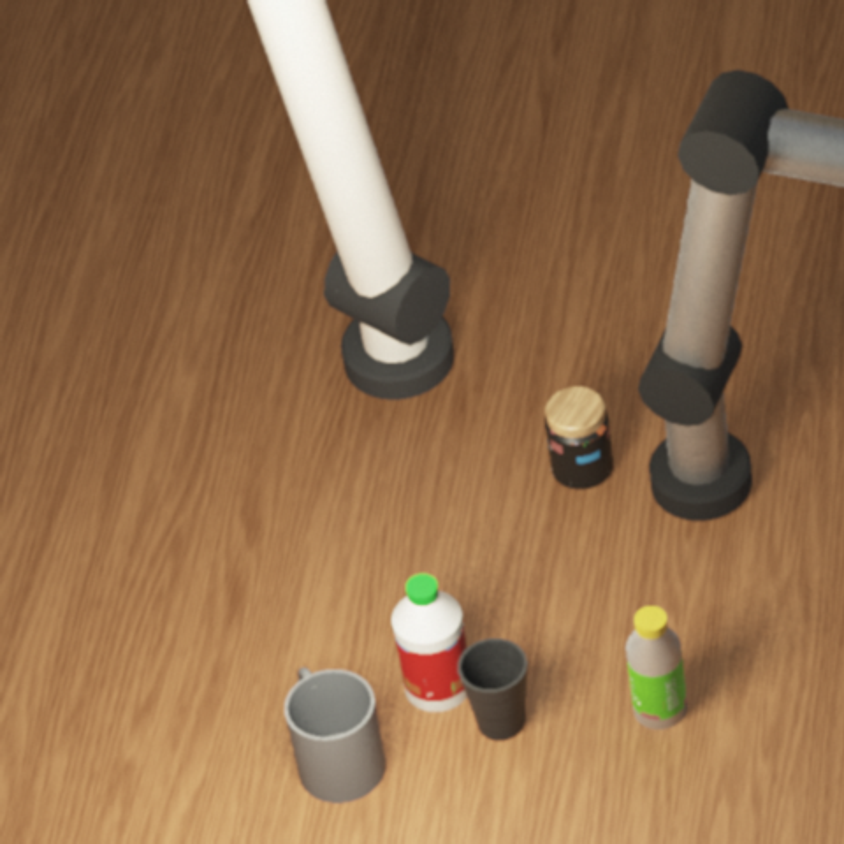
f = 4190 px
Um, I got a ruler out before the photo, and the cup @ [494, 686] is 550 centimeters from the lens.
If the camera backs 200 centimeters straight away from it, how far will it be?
750 centimeters.
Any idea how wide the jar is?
9 centimeters.
